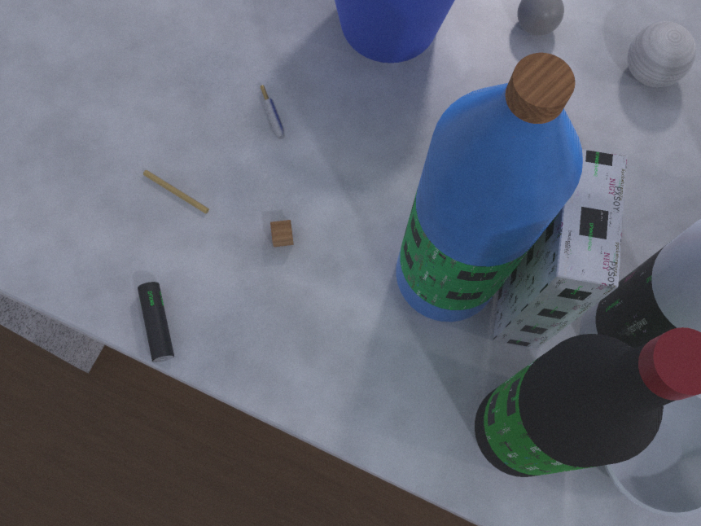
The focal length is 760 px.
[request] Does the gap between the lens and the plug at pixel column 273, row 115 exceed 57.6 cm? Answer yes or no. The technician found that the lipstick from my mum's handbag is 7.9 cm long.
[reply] yes
